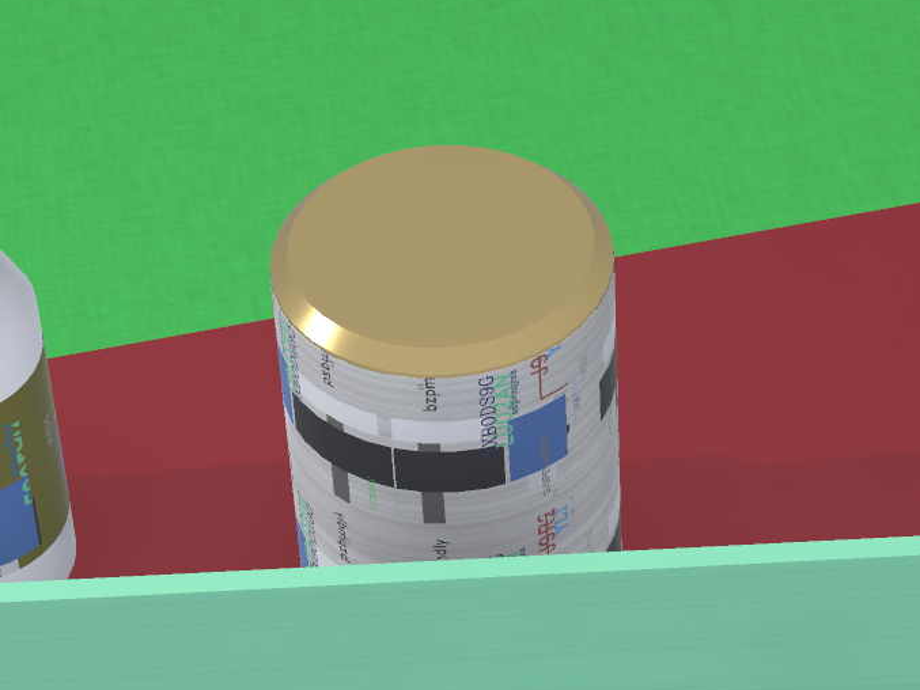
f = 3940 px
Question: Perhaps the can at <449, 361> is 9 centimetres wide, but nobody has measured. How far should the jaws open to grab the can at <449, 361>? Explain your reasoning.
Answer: Distance from the camera ≈ 84.7 cm
Edge pixels: (279, 361), (616, 343)
Apparent span = √((616 - 279)² + (361 - 343)²) = 337 px
True span = distance from the camera · apparent span / focal length = 84.7 · 337 / 3940 = 7.2 cm
